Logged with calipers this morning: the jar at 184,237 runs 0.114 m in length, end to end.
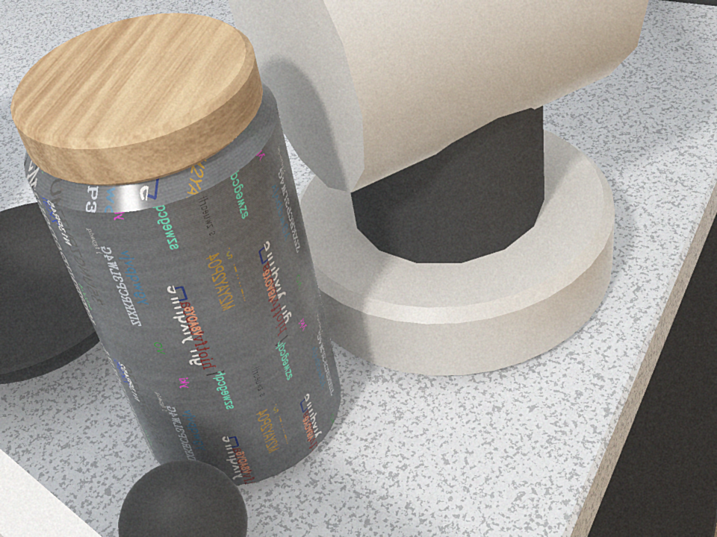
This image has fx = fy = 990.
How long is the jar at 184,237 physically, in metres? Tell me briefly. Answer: 0.114 m end to end.
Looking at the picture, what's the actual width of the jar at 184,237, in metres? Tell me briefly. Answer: 0.051 m wide.
